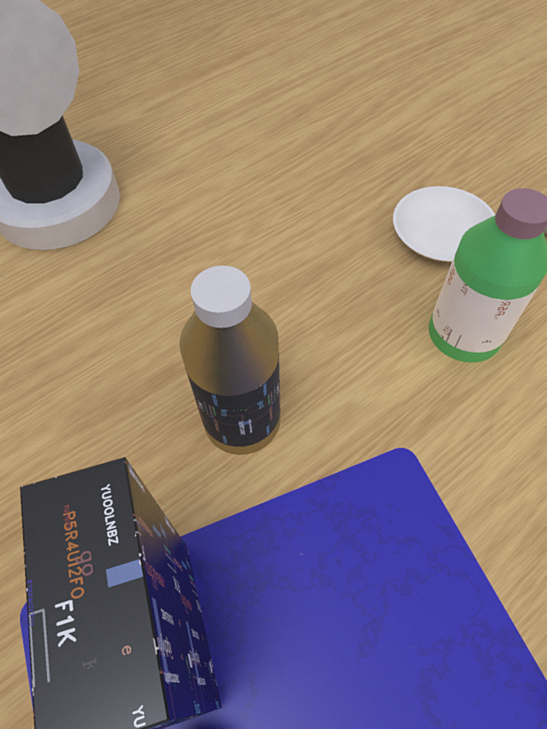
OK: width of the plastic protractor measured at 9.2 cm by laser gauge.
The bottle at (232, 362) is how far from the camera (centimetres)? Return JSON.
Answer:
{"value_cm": 29}
